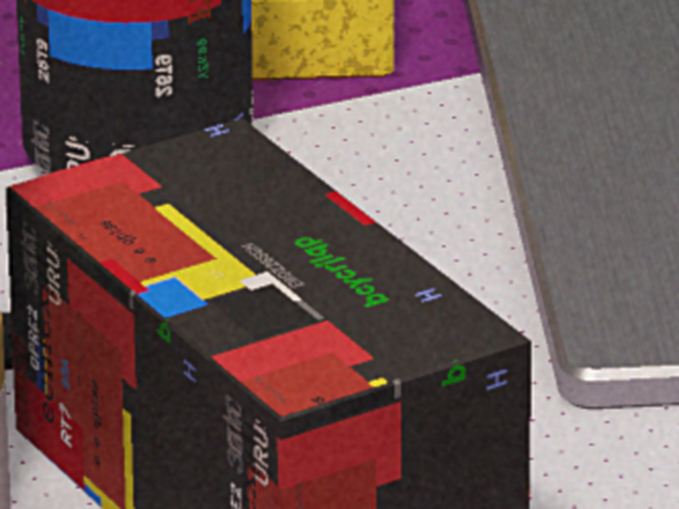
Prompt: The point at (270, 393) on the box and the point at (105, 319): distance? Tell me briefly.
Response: Approximately 7.4 centimetres.

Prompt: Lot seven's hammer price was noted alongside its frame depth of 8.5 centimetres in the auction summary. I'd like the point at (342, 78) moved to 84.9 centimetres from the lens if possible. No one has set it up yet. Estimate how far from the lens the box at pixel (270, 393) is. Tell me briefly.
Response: It's roughly 118.7 centimetres from the lens.

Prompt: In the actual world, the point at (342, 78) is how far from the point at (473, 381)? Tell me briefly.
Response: I'd say 29.4 centimetres.

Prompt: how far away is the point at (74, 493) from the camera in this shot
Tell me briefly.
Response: Roughly 128.5 centimetres.

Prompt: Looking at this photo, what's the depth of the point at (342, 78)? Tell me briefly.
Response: It's 148.4 centimetres away.

